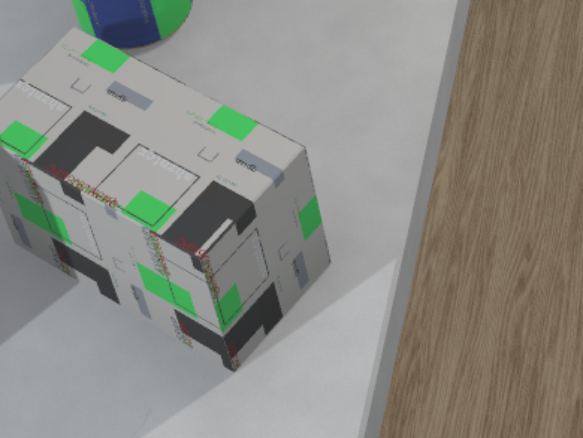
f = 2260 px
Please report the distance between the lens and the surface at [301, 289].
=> 91.1 cm
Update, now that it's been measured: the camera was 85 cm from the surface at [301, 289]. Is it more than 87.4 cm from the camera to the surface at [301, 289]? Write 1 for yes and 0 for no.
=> 0
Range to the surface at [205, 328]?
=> 82.3 cm
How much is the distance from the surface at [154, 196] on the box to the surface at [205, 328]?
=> 5.5 cm
